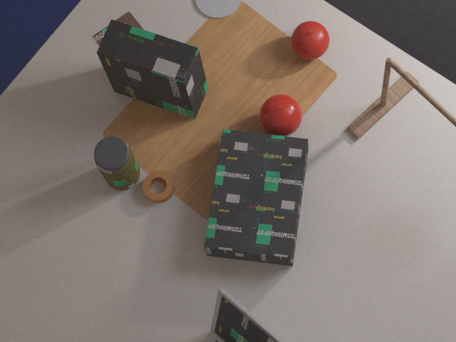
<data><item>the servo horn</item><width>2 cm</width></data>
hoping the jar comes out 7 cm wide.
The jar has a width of 6 cm.
